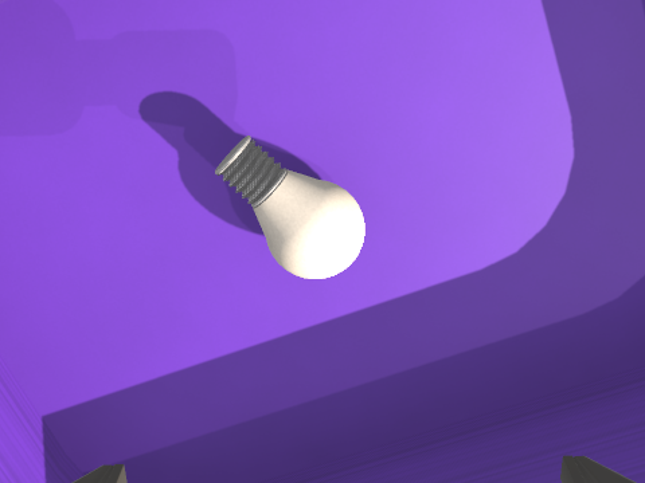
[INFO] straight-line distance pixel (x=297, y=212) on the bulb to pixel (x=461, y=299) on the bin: 2.6 inches
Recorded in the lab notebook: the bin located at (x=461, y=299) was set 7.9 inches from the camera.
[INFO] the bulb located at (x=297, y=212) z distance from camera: 6.6 inches
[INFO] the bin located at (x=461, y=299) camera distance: 7.9 inches
